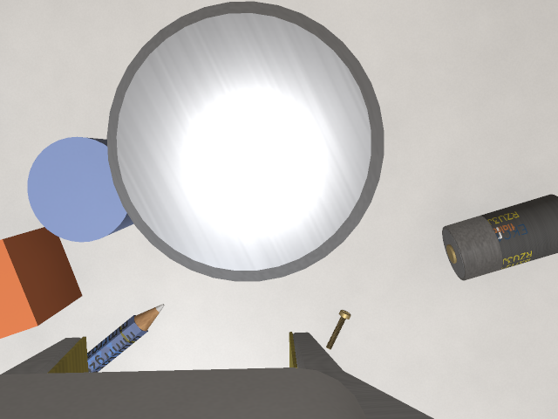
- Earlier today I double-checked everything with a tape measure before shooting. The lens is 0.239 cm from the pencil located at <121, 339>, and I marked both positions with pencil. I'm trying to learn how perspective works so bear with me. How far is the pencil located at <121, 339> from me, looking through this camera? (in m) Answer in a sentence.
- 0.239 cm can't be right. It looks like about 0.239 m.
